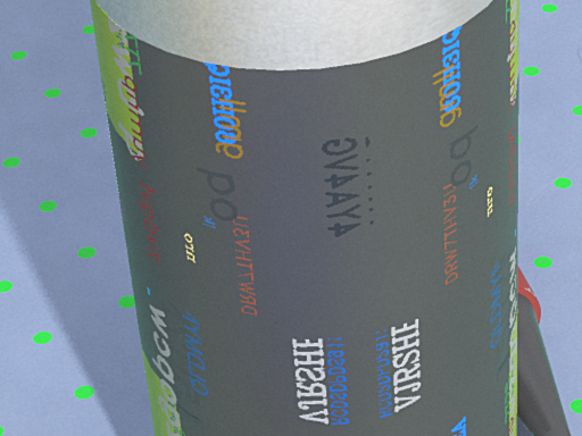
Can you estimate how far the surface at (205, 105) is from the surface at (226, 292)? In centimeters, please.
Somewhere around 3.3 cm.

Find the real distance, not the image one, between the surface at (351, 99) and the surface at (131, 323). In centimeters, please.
14.1 cm or so.

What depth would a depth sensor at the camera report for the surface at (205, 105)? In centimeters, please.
Roughly 27.3 cm.

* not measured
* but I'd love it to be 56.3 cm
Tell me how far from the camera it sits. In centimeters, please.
About 27.3 cm.

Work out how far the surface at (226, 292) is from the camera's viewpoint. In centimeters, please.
It's 29.3 cm away.

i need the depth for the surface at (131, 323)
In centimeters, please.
Somewhere near 40 cm.

